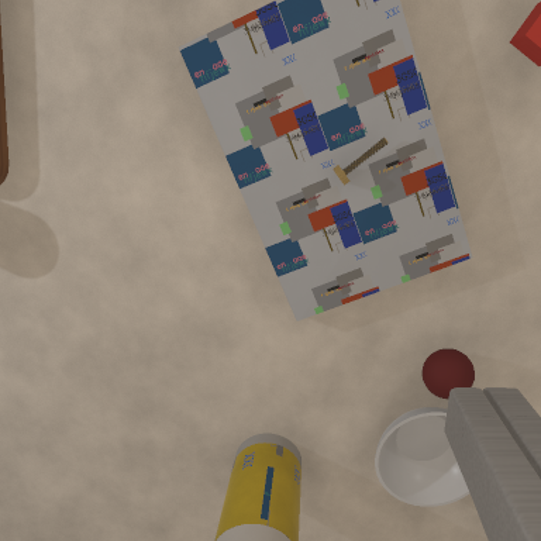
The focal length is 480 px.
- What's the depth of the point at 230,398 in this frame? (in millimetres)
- 441 mm.
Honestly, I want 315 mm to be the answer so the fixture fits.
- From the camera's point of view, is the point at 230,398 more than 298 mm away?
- Yep.
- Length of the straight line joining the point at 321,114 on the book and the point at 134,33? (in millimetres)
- 145 mm.
